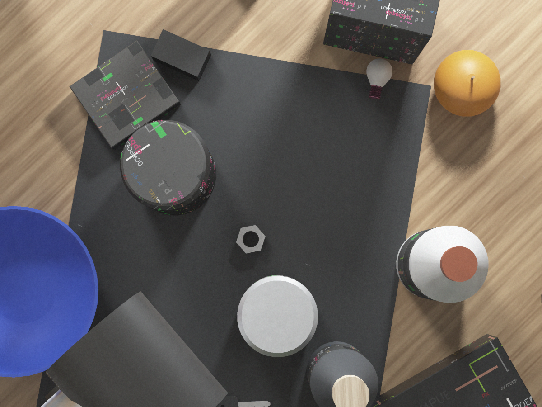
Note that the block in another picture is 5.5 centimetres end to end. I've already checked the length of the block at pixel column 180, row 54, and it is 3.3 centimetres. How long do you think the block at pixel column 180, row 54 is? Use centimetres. 3.3 centimetres.
